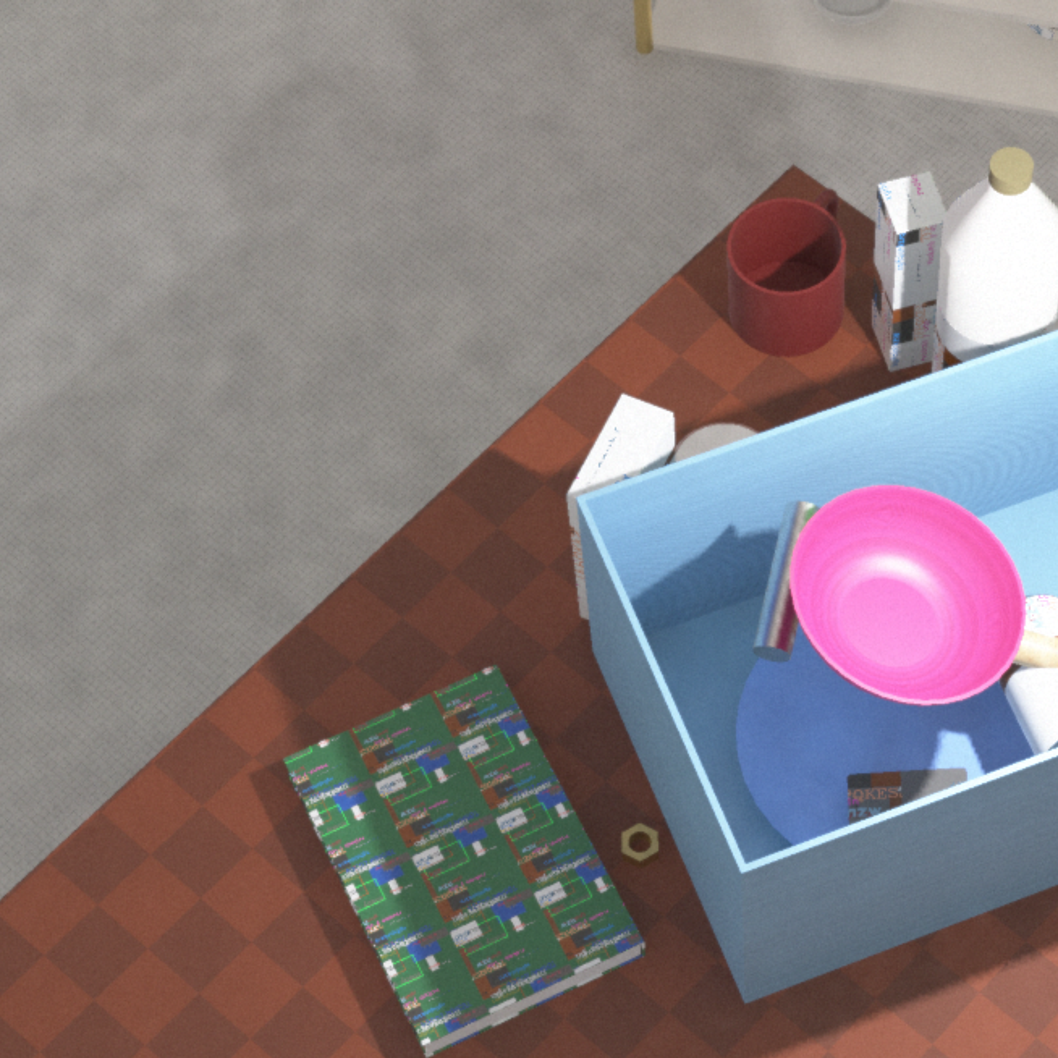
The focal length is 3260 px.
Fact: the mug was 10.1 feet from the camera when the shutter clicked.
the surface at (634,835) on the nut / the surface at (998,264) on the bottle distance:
1.9 feet
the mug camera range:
10.1 feet
